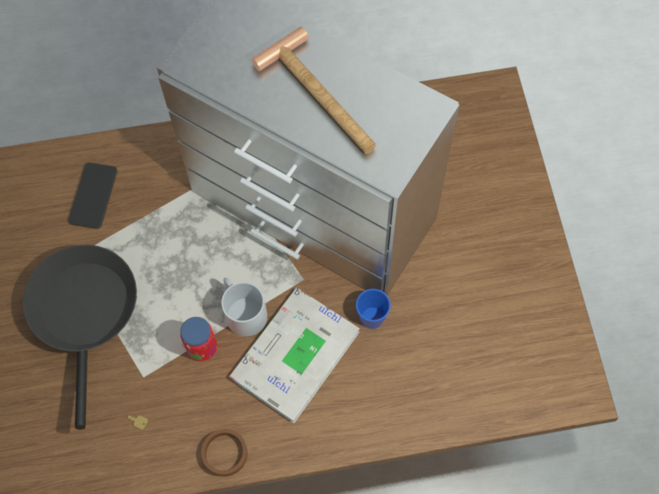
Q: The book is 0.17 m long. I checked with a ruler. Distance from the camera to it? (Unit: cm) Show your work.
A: Physical size ≈ 17.0 cm, as given
Opposite edges: (261, 400), (327, 308)
Apparent size = sqrt((327 - 261)^2 + (400 - 308)^2) = 113 px
Focal length ≈ 1040 px
Distance from the camera = focal length * physical size / apparent size = 1040 * 17.0 / 113 = 156.5 cm
